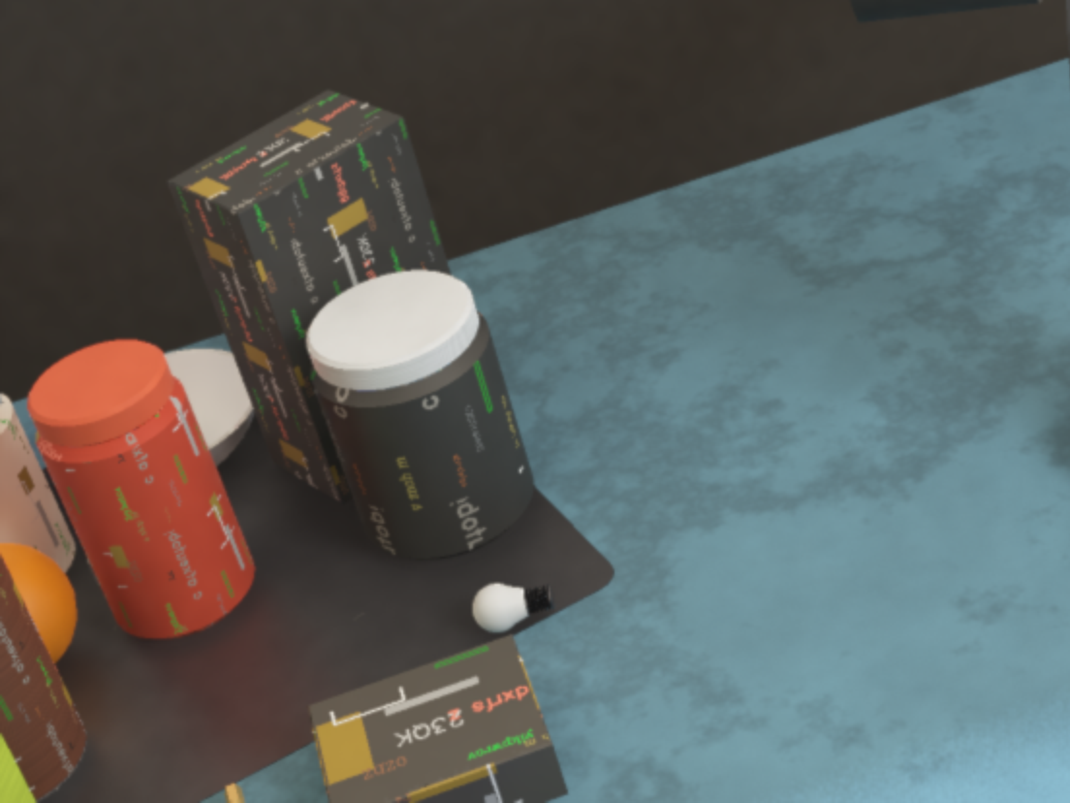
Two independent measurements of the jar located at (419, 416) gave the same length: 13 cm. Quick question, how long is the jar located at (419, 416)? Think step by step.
Real size ~ 13.0 cm, as given
No estimate is needed, so the answer is 13.0 cm.
